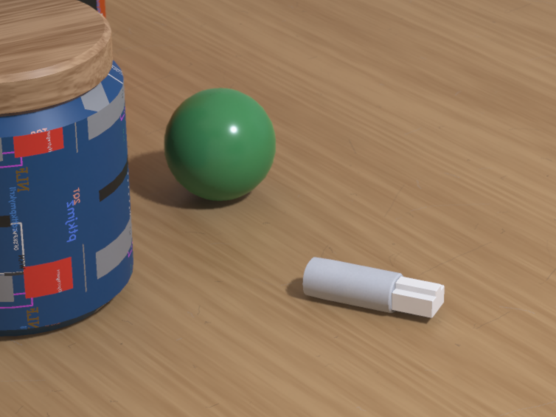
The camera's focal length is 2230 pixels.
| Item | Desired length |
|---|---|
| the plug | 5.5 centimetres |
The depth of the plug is 76.7 centimetres.
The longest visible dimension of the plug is 4.9 centimetres.
